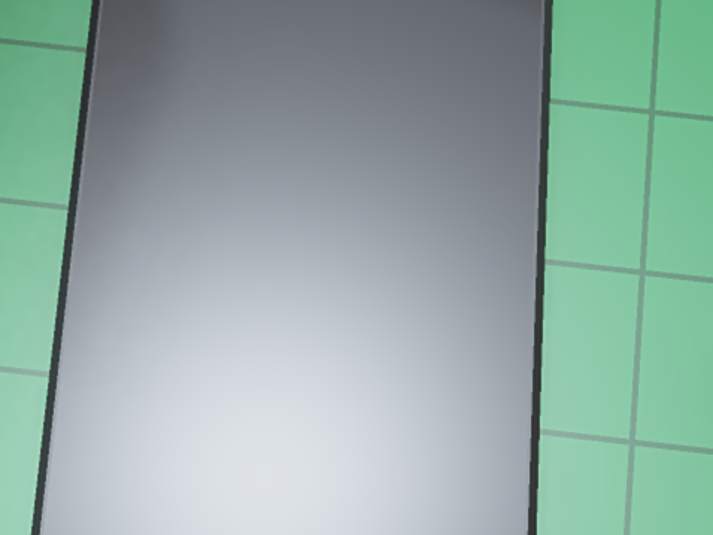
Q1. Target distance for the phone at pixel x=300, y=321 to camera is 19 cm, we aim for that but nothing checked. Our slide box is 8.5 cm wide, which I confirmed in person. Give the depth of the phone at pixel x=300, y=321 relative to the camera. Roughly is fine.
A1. 22 cm.

